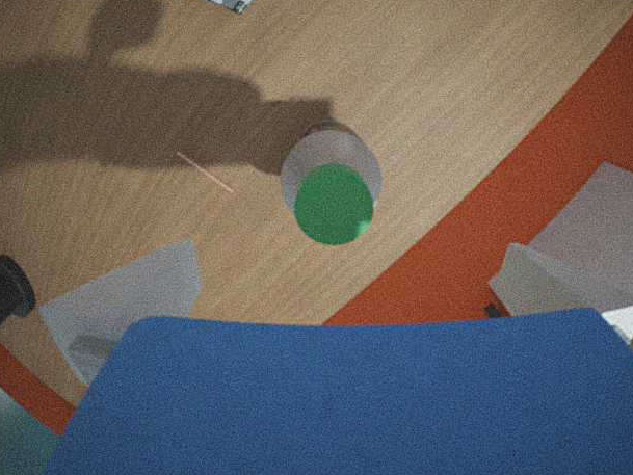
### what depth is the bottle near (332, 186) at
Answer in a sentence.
Its depth is about 114 mm.

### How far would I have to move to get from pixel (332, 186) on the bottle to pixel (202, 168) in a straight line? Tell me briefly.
roughly 151 mm

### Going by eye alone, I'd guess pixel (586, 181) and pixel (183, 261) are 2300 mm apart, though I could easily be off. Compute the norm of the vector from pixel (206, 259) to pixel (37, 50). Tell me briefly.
About 269 mm, straight-line.

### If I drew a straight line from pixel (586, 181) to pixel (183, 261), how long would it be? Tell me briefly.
Approximately 1613 mm.

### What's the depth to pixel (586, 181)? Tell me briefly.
Somewhere near 1053 mm.

